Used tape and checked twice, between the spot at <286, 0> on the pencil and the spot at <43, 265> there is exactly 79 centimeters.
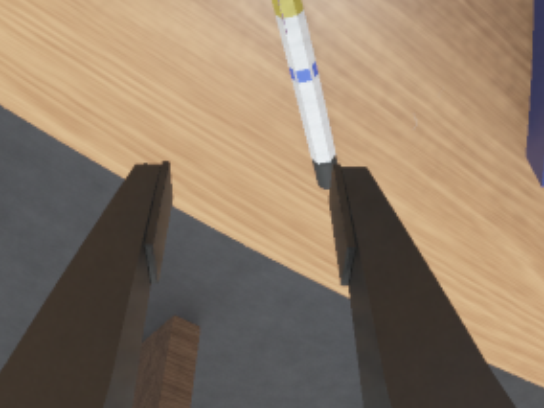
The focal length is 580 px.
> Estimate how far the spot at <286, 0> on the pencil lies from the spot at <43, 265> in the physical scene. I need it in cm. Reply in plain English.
It's 79 centimeters, as stated.
